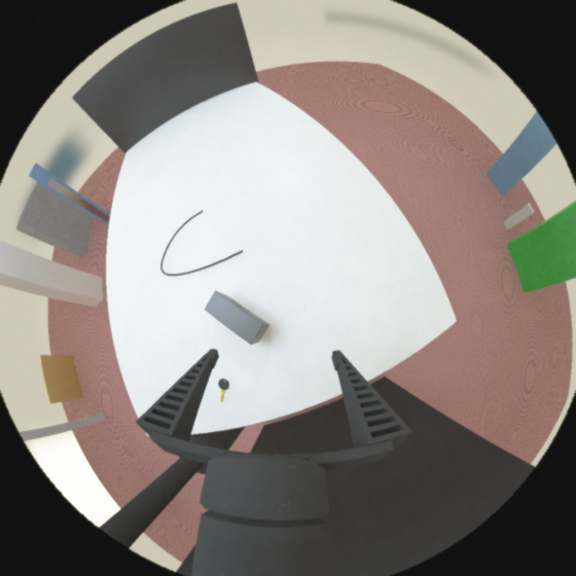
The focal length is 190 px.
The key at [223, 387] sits 27.7 cm from the camera.
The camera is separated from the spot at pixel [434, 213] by 102.6 cm.
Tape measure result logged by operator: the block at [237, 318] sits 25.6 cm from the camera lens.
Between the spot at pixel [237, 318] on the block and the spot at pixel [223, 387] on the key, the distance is 13.1 cm.
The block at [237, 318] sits 25.6 cm from the camera.
